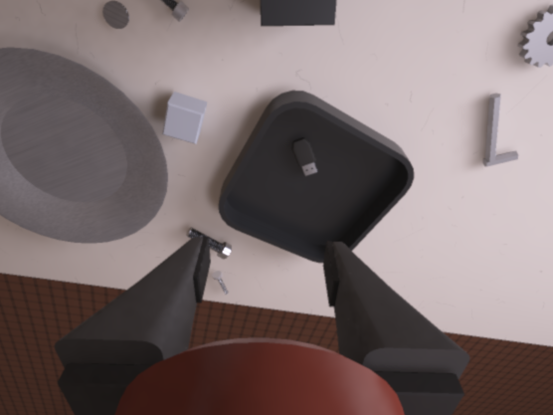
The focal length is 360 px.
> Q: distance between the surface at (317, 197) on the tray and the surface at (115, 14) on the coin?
Around 23.5 centimeters.
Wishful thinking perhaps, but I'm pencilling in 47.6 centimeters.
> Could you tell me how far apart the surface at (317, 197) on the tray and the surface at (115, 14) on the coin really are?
Looks like 23.5 centimeters.
